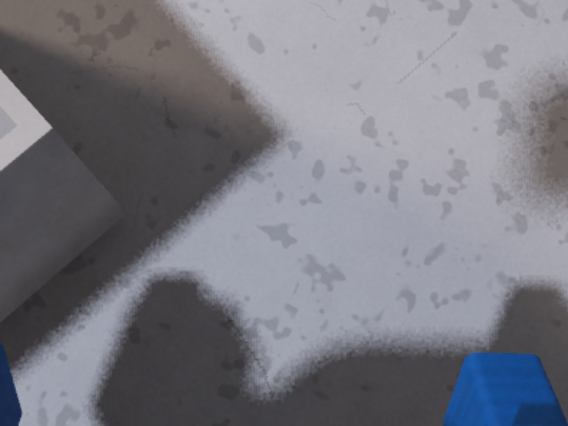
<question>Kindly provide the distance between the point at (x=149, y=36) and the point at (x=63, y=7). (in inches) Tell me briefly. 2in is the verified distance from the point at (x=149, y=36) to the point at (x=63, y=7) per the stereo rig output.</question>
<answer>Straight line: 2in.</answer>
